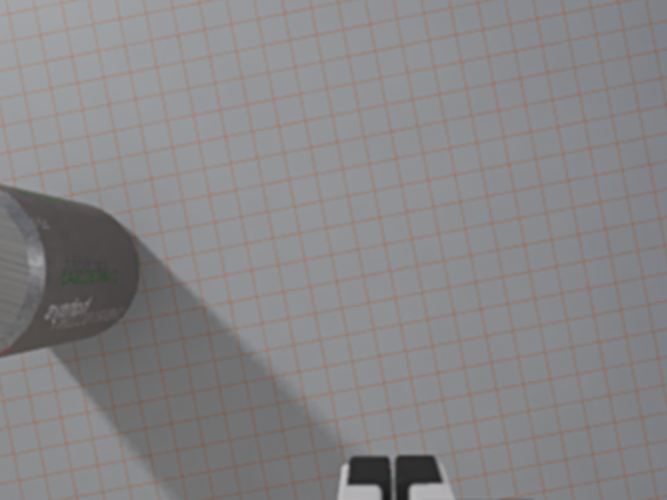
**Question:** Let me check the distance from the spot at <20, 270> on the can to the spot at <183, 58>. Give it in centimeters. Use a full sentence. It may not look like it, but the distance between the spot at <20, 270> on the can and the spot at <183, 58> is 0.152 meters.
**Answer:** The distance from the spot at <20, 270> on the can to the spot at <183, 58> is 15.2 centimeters.

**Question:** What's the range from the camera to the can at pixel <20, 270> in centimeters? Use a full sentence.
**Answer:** Along the camera's viewing axis, the can at pixel <20, 270> is 25.1 centimeters out.

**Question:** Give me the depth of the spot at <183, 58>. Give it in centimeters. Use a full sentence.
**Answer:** The depth of the spot at <183, 58> is 35.6 centimeters.

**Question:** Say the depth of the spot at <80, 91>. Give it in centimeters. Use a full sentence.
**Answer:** The z-distance from the camera to the spot at <80, 91> is 35.9 centimeters.

